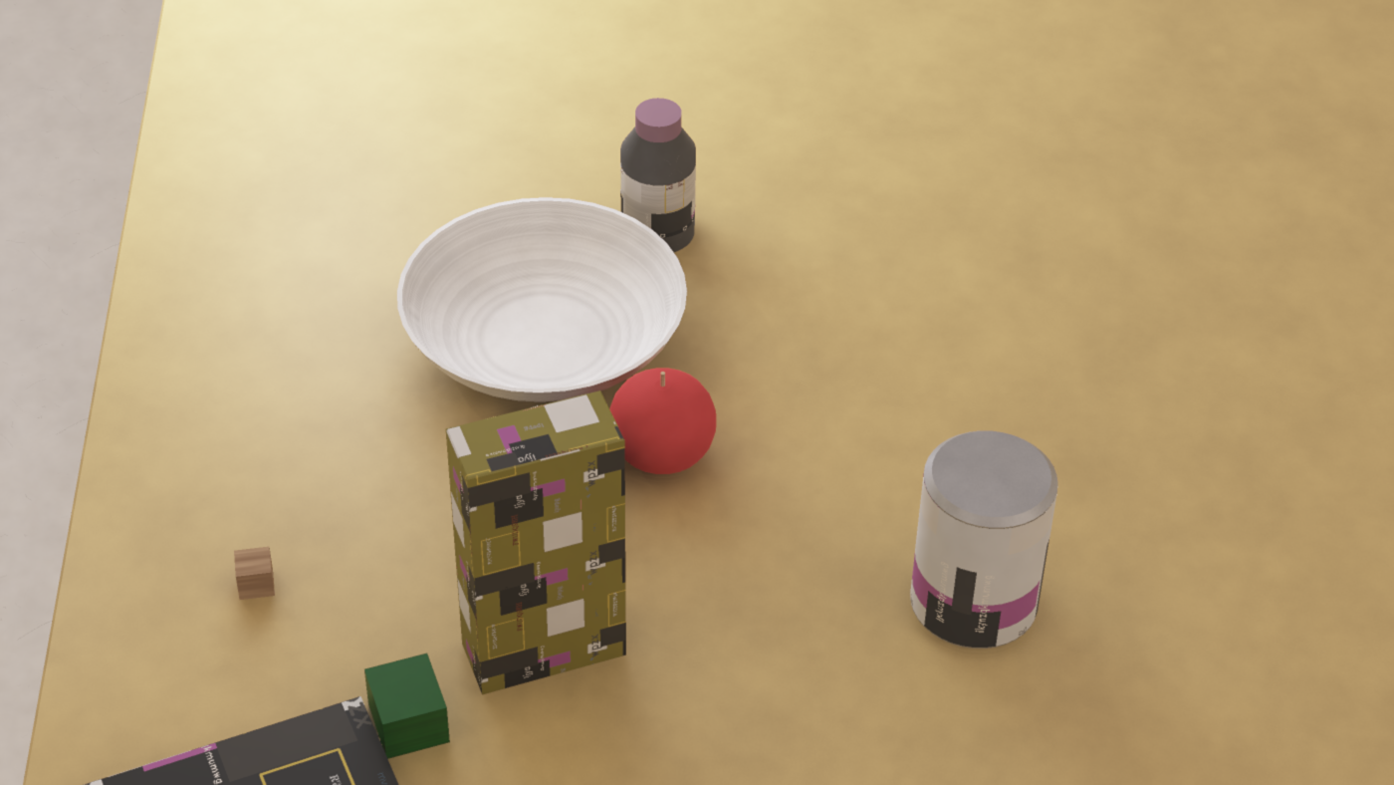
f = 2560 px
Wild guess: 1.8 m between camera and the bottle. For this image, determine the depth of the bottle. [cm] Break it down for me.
Physical size ~ 4.9 cm
Edge pixels: (620, 175), (695, 175)
Size in pixels = 695 - 620 = 75 px
Distance from the camera = focal length * physical size / size in pixels = 2560 * 4.9 / 75 = 167.3 cm
